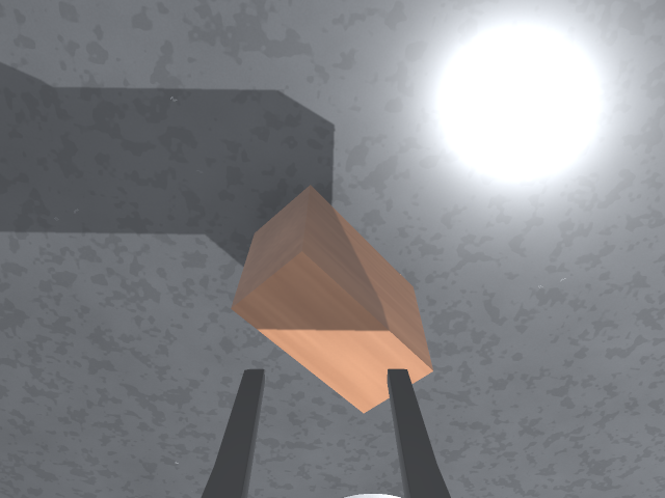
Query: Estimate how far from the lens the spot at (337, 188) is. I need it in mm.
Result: 221 mm
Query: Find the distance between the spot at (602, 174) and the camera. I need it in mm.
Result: 217 mm
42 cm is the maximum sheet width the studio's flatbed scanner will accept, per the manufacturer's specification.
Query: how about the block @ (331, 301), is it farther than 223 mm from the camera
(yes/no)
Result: no
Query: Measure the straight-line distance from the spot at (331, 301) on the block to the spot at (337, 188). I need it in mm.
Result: 64 mm
